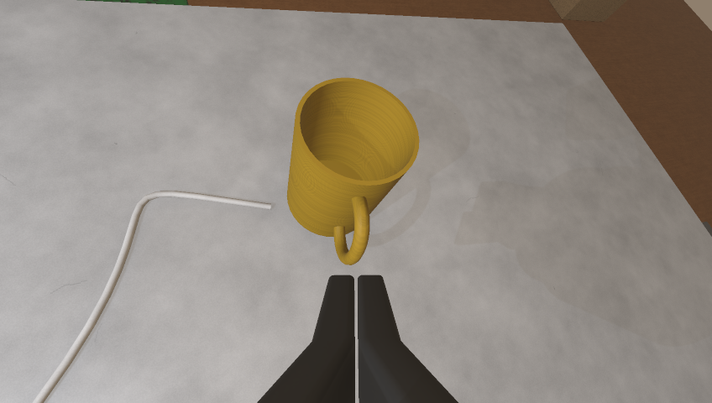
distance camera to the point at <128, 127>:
0.264 metres
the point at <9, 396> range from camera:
0.181 metres
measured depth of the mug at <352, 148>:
0.275 metres
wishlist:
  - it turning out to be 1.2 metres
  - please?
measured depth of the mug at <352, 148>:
0.275 metres
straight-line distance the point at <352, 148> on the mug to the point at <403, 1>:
1.929 metres
